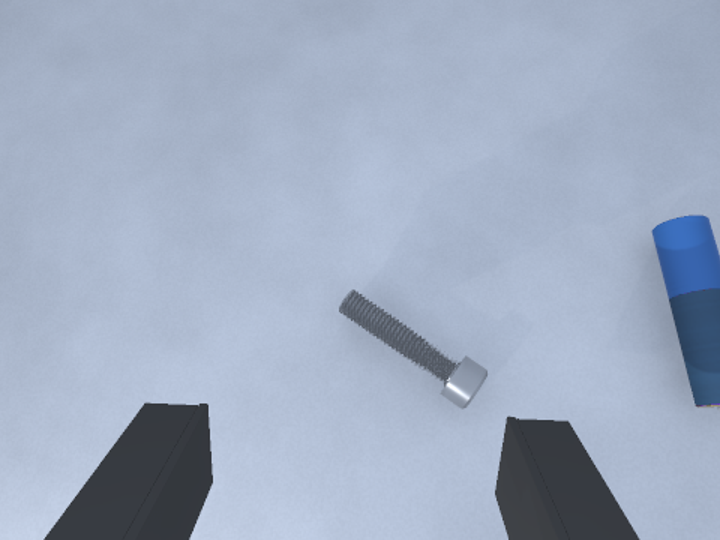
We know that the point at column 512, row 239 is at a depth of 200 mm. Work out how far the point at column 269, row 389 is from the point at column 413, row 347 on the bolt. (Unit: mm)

Straight line: 56 mm.

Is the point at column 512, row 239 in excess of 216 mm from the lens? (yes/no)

No

